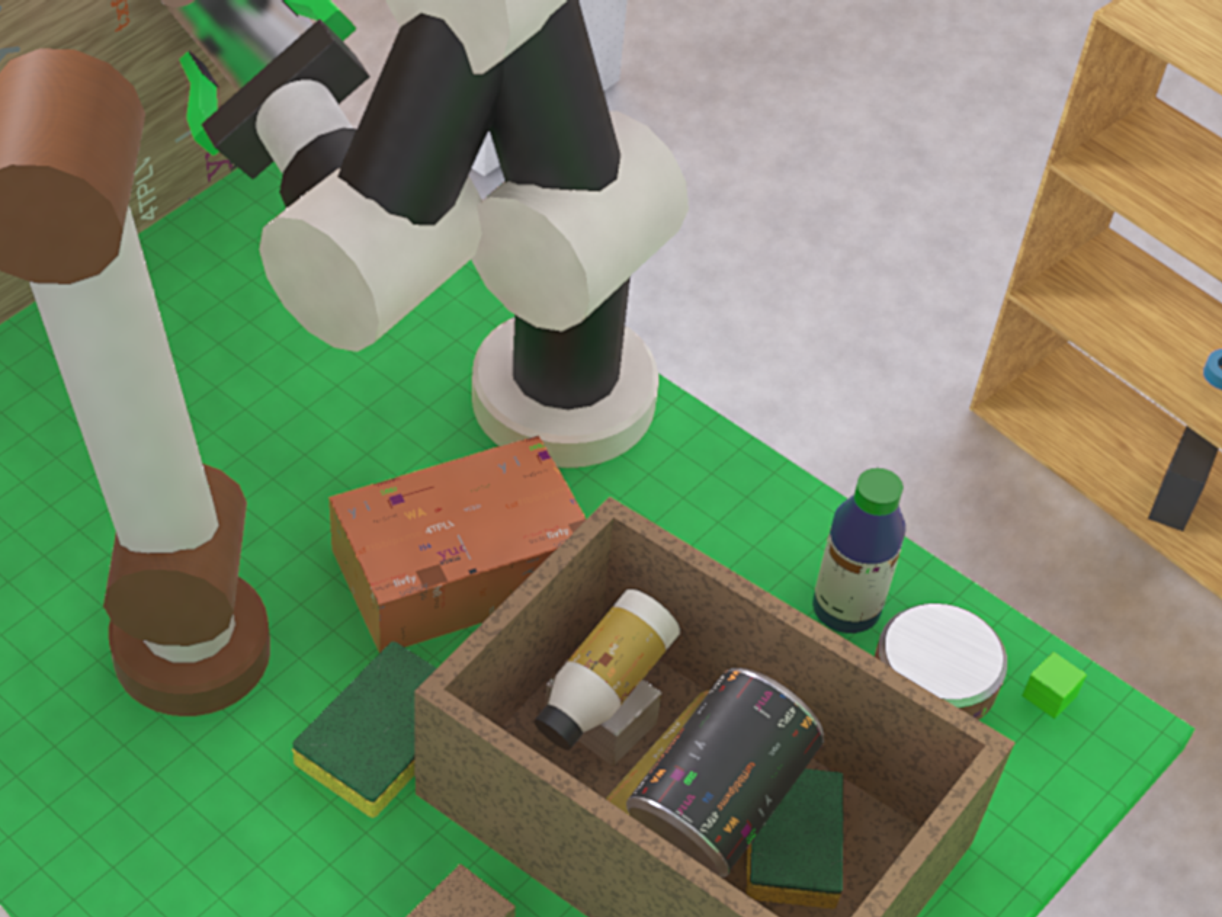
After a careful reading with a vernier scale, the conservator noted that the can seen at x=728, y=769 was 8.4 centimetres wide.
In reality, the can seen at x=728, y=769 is 8.4 centimetres wide.
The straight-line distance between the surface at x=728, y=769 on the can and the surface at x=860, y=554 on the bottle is 26.1 centimetres.
